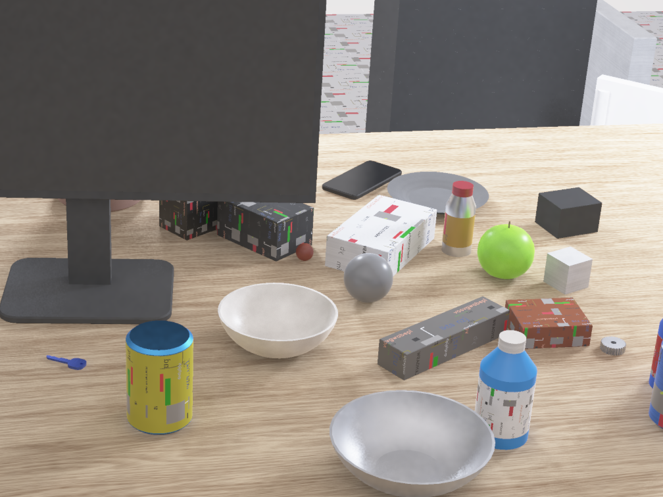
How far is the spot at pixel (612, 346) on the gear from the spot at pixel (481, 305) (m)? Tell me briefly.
approx 0.18 m
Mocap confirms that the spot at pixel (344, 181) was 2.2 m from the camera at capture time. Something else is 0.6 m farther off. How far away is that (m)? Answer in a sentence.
Going by the figure you gave, it's 2.8 m.
